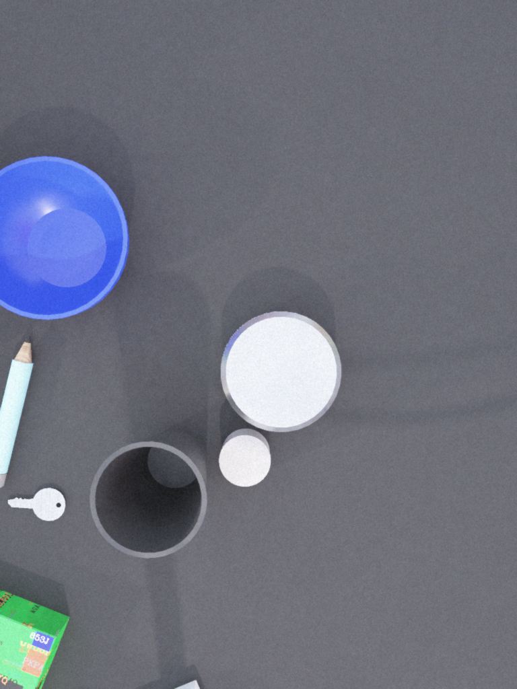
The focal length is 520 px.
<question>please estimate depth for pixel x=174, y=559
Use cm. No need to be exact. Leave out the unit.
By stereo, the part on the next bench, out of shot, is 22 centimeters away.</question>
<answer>40</answer>
